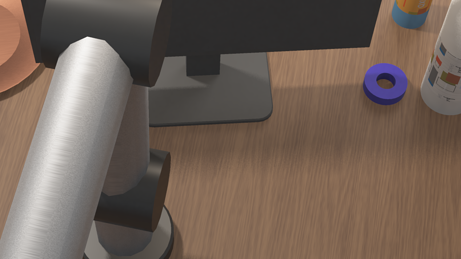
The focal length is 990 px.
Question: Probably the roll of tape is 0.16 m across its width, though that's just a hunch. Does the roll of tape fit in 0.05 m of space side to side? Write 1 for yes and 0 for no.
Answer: 0

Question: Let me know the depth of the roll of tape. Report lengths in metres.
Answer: ~1.62 m.

